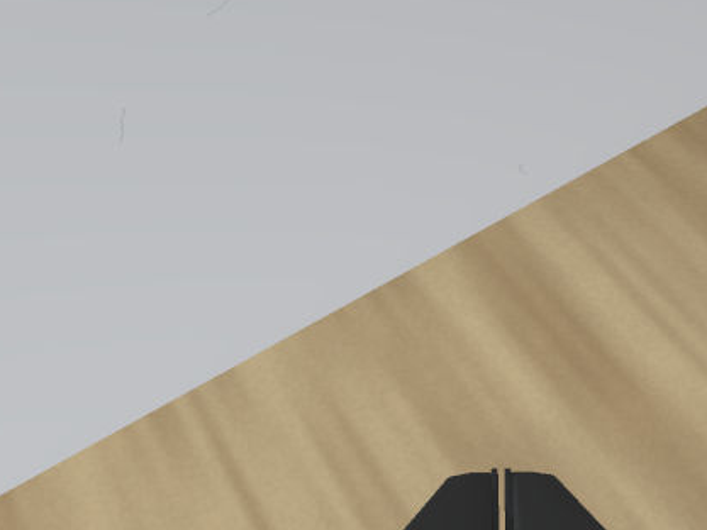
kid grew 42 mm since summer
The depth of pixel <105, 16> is 212 mm.
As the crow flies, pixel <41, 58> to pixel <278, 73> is 49 mm.
